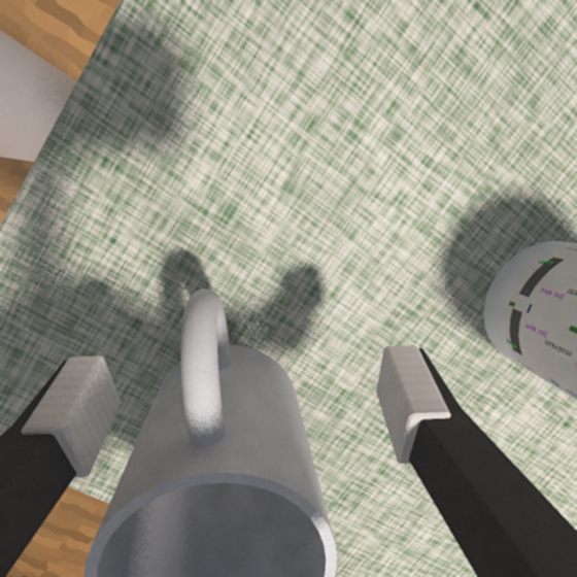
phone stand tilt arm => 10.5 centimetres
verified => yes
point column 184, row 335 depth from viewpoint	9.8 centimetres
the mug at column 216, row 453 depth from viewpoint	9.6 centimetres
